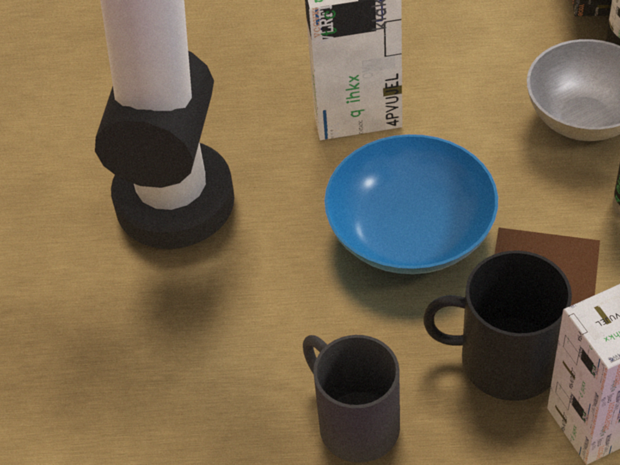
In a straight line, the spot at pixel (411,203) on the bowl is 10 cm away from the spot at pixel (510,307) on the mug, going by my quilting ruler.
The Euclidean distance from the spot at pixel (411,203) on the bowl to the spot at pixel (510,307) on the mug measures 10 cm.
